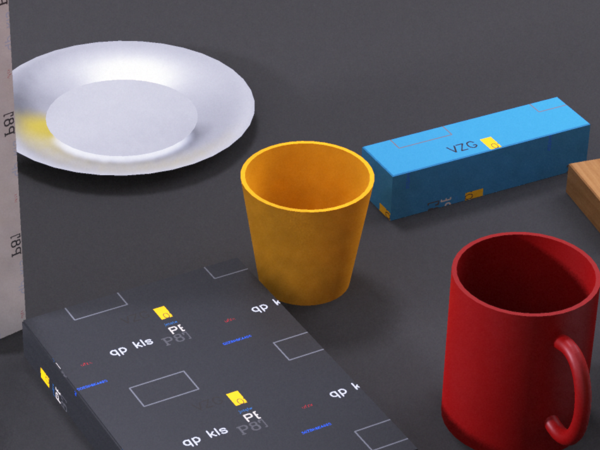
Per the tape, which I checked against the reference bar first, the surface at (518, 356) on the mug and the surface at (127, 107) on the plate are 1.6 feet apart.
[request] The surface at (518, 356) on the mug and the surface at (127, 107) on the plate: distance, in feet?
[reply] 1.6 feet
